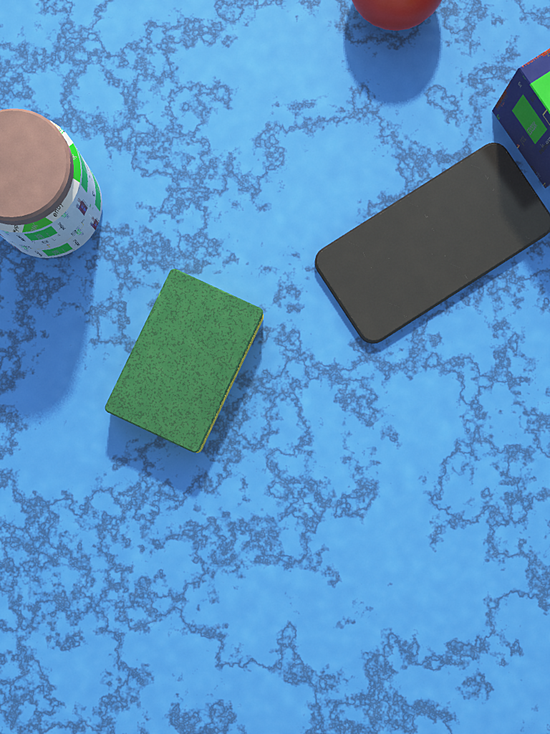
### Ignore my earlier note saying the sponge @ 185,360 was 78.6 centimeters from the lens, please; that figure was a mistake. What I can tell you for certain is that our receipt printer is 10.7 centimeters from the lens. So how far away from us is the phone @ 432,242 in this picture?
Approximately 72.4 centimeters.

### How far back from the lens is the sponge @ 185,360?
Approximately 69.7 centimeters.

